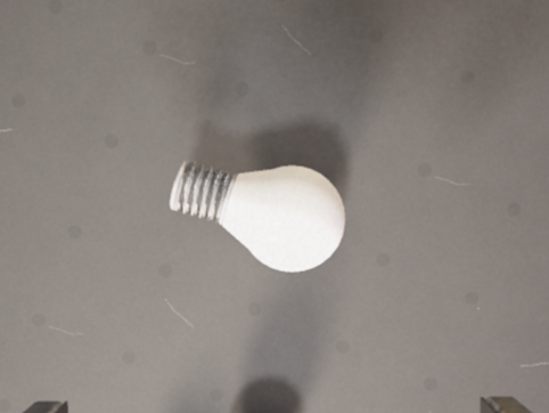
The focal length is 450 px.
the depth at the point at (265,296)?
24.5 centimeters.
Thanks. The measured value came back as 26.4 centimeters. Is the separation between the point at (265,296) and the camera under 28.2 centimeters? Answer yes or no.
Yes.
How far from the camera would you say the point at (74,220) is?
26 centimeters.
